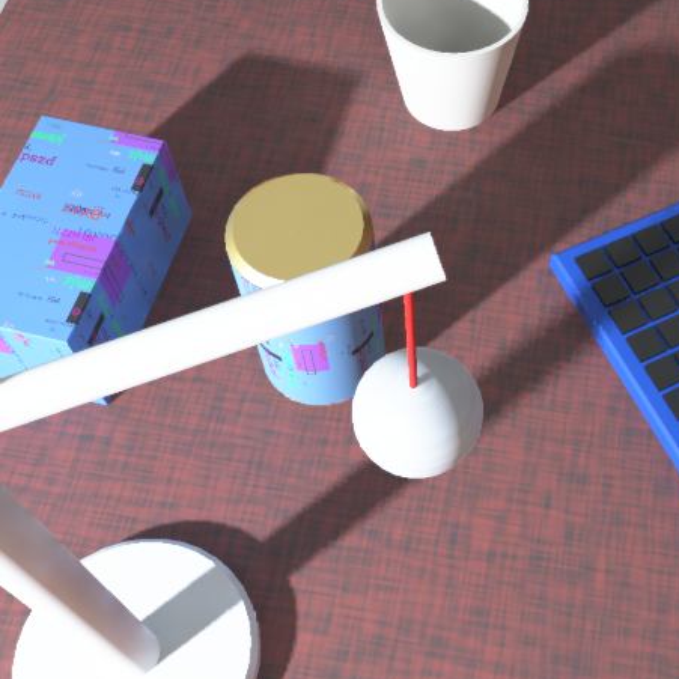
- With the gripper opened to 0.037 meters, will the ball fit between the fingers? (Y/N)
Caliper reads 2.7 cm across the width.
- Y
